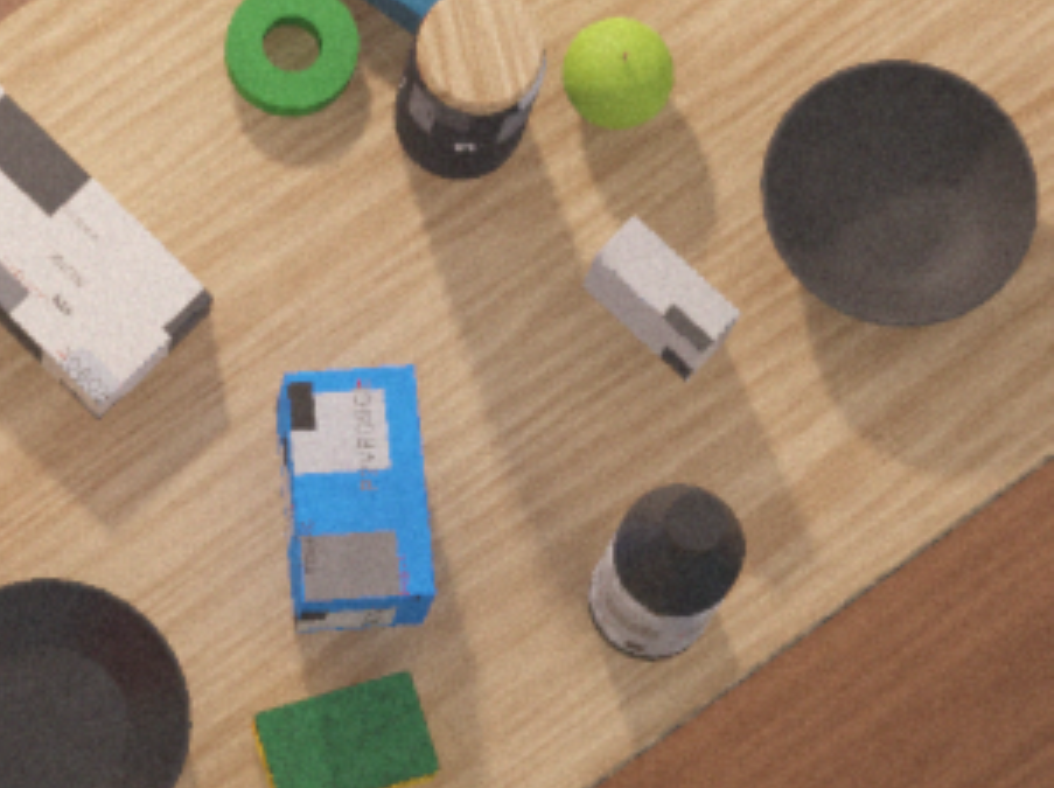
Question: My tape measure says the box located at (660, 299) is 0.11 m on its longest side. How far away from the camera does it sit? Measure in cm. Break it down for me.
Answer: True size = 11.0 cm, as given
Opposite edges: (603, 246), (714, 348)
Size in the image = √((714 - 603)² + (348 - 246)²) = 151 px
Focal length ≈ 5990 px
Depth = focal length · true size / size in the image = 5990 · 11.0 / 151 = 436.4 cm
